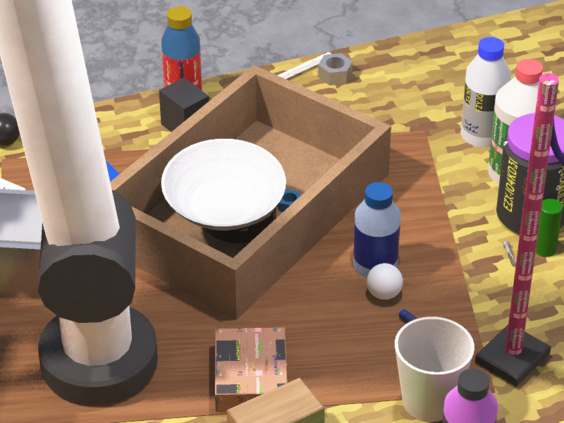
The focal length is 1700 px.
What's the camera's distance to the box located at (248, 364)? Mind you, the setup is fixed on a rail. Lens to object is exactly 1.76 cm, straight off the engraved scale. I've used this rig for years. Roughly 1.76 m. The 1.76 cm figure must have the wrong number or unit.
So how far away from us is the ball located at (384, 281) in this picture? 1.84 m.
